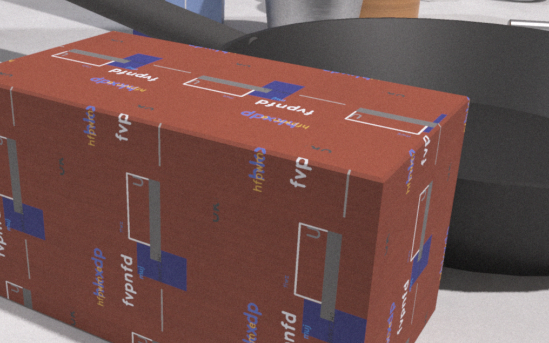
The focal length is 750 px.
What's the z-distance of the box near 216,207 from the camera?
The depth is 7.1 inches.
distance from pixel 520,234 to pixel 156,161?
Just about 5 inches.
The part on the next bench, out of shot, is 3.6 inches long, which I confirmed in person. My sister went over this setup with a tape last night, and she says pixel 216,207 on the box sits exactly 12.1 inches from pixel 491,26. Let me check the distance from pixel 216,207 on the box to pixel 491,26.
It comes to 12.1 inches.
